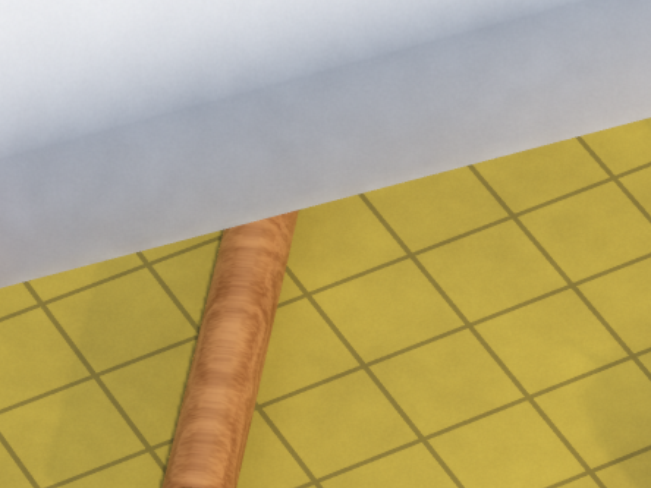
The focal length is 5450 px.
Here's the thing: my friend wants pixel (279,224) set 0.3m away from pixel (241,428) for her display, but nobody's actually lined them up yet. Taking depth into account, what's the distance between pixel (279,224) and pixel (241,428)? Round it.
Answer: Roughly 0.1m
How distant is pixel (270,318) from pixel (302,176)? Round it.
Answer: Roughly 0.6m
